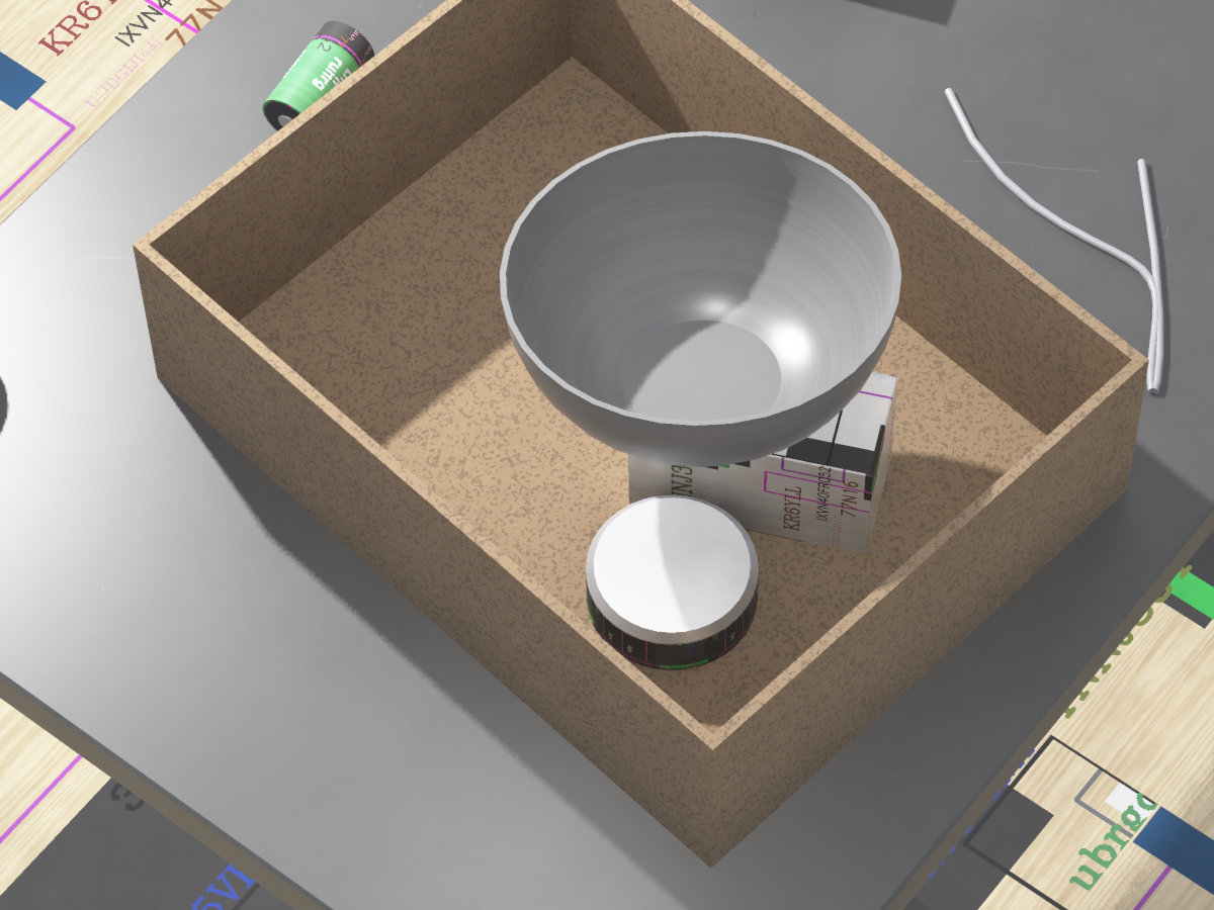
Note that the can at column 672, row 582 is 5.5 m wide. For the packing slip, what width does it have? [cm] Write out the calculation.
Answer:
5.5 m can't be right, so I'll go by the picture.
Depth ≈ 210.9 cm
Opposite edges: (586, 583), (758, 583)
Apparent size = 758 - 586 = 172 px
Focal length ≈ 4310 px
Physical size = depth × apparent size / focal length = 210.9 × 172 / 4310 = 8.4 cm
